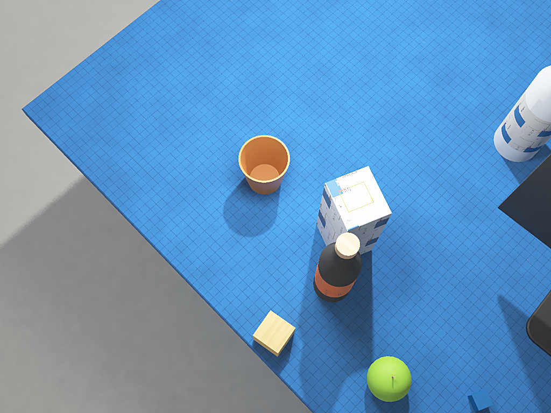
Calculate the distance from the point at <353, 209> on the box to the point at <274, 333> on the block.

Approx. 230 mm

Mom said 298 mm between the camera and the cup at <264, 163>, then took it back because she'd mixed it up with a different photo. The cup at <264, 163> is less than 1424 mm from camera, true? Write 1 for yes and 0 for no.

1

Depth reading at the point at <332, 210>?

Approx. 922 mm

